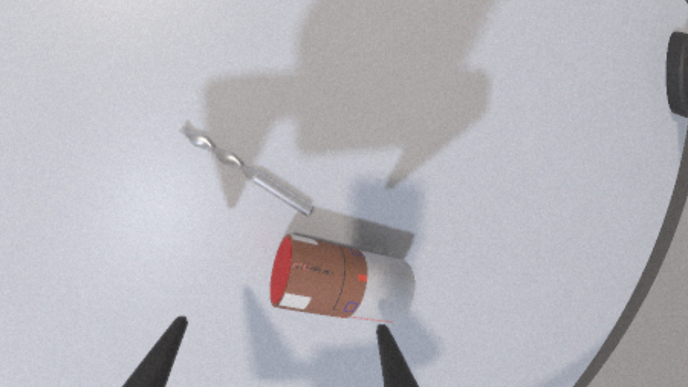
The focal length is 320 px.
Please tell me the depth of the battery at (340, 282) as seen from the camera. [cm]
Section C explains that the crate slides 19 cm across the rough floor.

12.8 cm

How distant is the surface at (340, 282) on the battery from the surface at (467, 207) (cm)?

8.7 cm

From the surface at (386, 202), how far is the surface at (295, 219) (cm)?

4.4 cm

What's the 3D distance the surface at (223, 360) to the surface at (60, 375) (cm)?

13.8 cm

